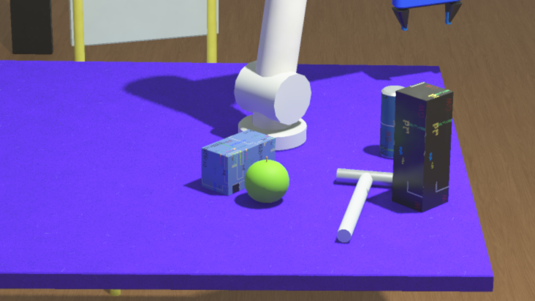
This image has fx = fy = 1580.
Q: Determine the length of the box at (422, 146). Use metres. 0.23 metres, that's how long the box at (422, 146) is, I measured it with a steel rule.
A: 0.23 metres
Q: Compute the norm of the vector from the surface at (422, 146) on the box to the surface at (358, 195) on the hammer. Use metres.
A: 0.15 metres
